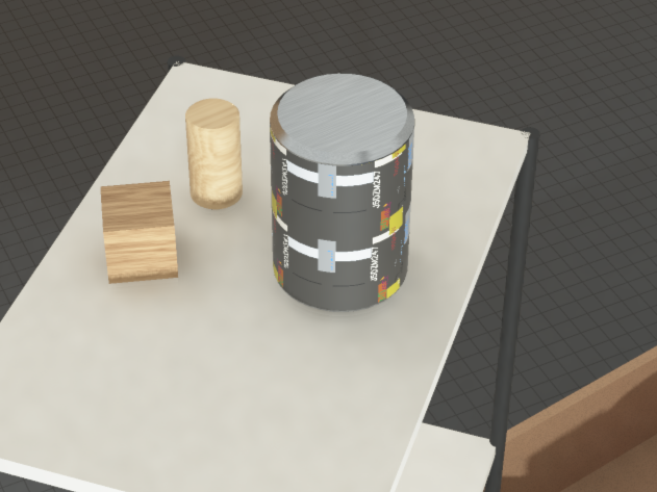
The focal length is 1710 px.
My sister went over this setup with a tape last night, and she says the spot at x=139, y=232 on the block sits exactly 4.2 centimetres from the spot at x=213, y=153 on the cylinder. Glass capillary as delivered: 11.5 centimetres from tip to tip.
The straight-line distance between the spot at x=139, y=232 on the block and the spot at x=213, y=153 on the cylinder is 4.2 centimetres.
